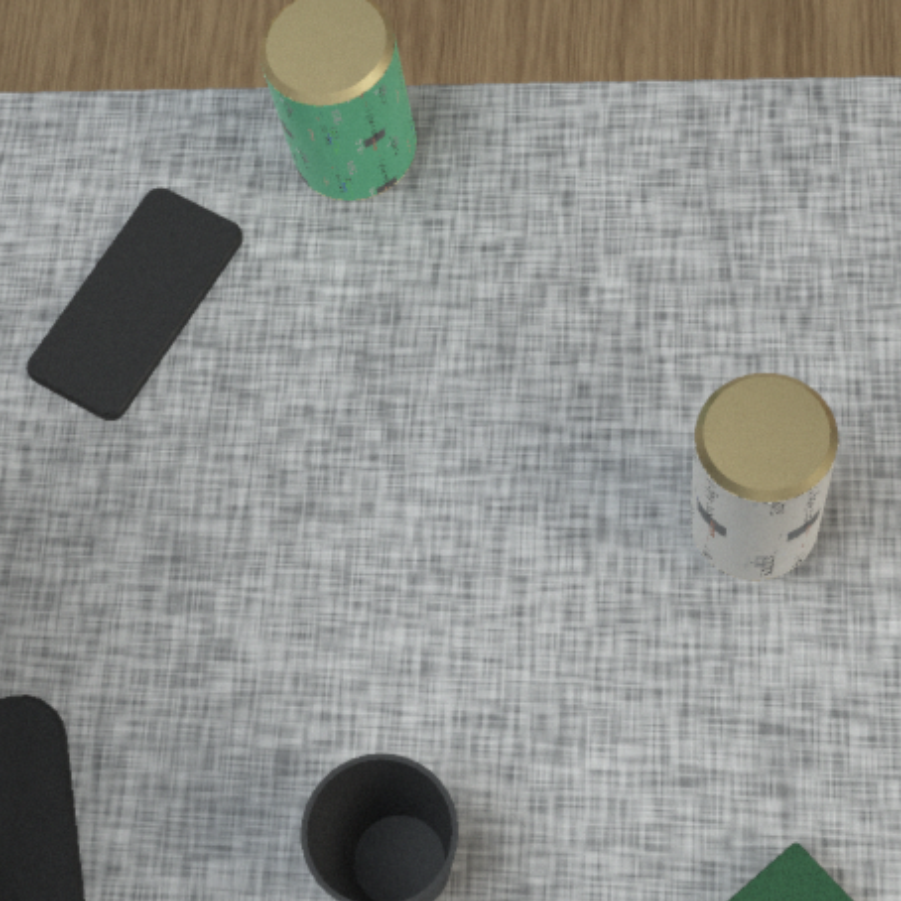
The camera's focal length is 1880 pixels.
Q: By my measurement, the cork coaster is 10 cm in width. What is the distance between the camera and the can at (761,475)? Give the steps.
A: True size ≈ 6.1 cm
Edges: (694, 473), (829, 479)
Apparent size = √((829 − 694)² + (479 − 473)²) = 135 px
Depth = focal length × true size / apparent size = 1880 × 6.1 / 135 = 84.9 cm
